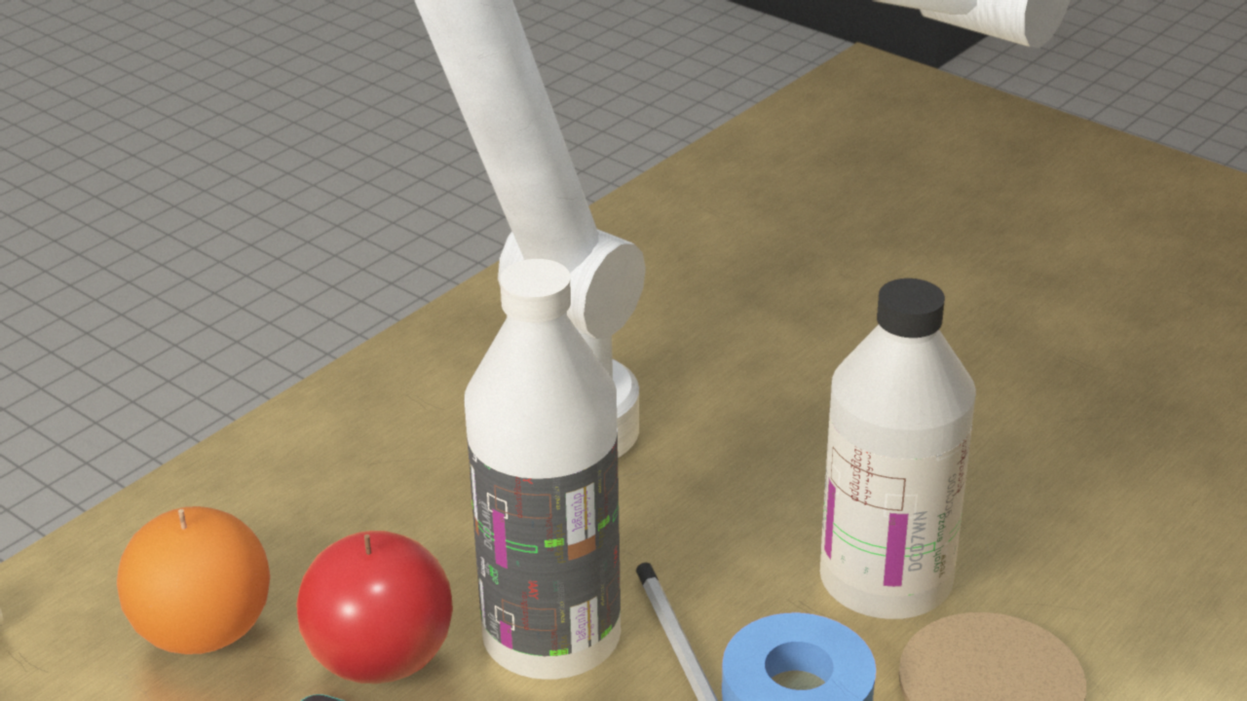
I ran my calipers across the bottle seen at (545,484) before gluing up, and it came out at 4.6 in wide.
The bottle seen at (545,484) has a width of 4.6 in.
